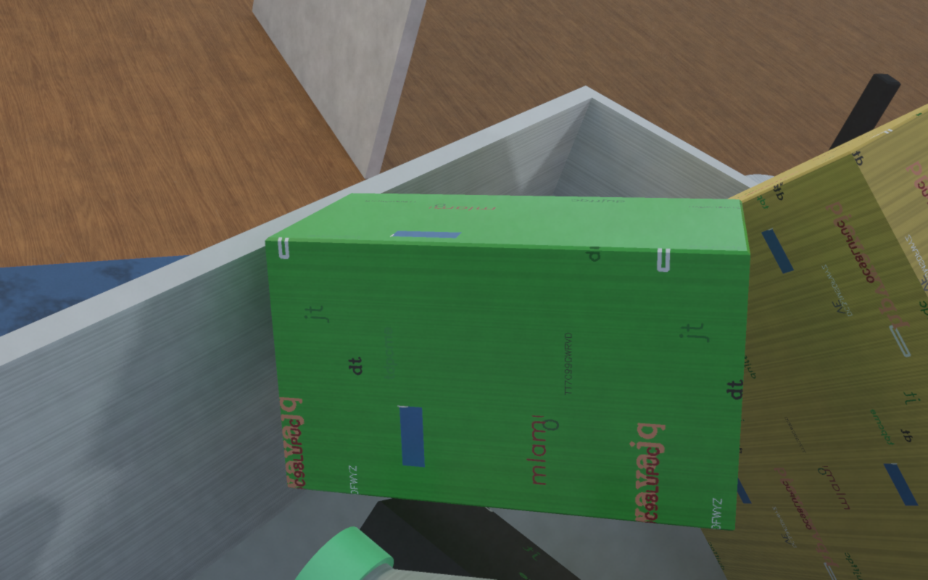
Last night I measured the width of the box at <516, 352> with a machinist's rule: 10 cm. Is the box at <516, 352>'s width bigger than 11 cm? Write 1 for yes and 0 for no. 0
